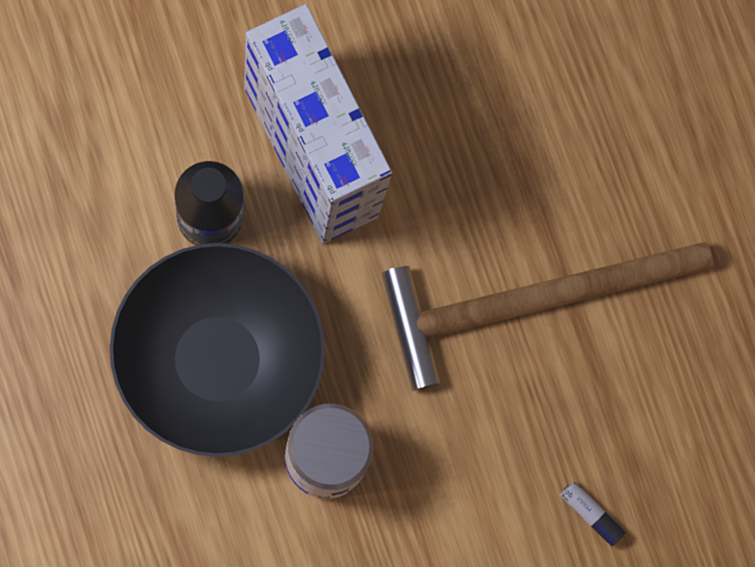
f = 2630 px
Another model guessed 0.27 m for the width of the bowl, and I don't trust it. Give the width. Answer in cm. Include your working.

Depth ≈ 233.1 cm
Edge pixels: (141, 274), (291, 424)
Size in the image = √((291 − 141)² + (424 − 274)²) = 212 px
True size = depth × size in the image ÷ focal length = 233.1 × 212 ÷ 2630 = 18.8 cm
